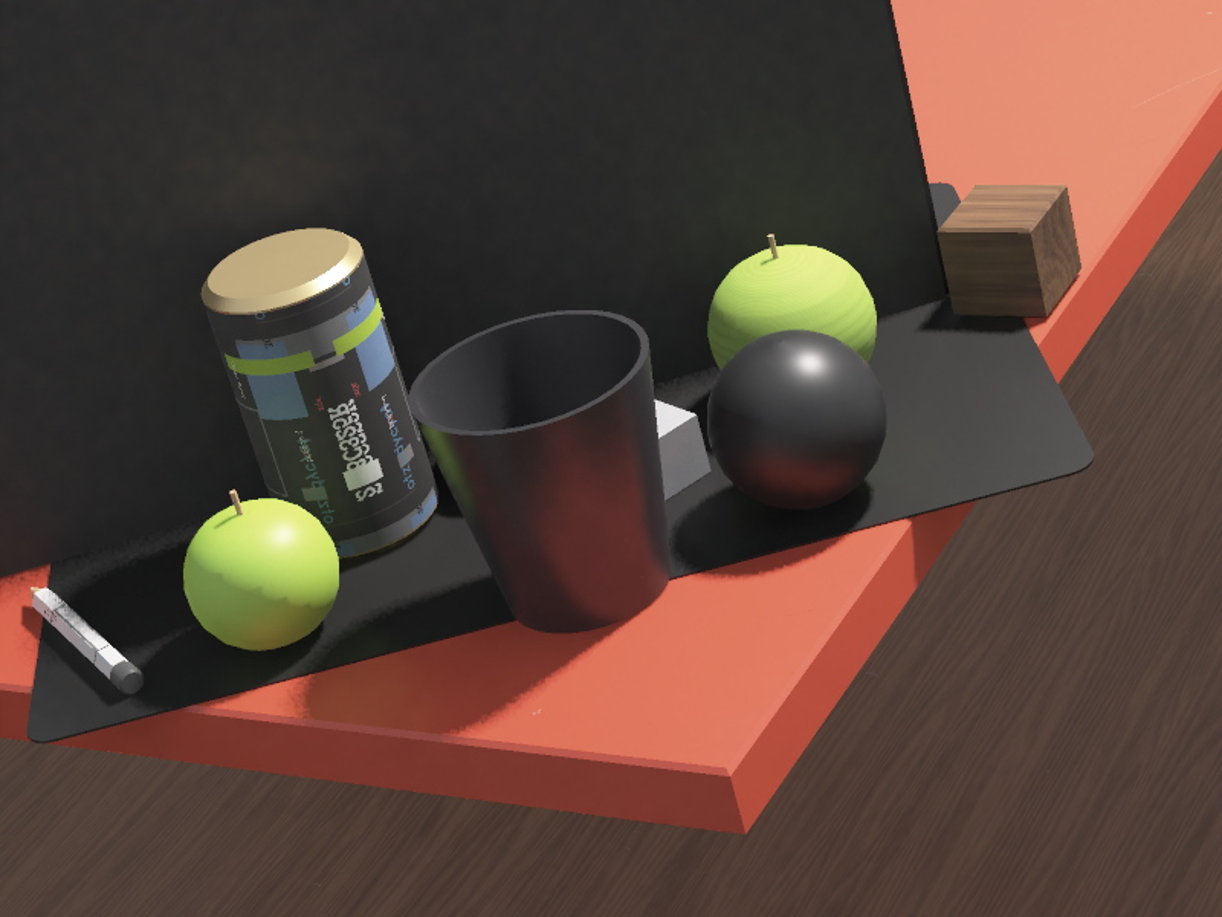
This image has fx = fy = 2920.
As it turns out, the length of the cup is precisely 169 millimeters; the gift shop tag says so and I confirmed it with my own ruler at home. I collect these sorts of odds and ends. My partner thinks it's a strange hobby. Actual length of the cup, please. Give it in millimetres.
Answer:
169 millimeters
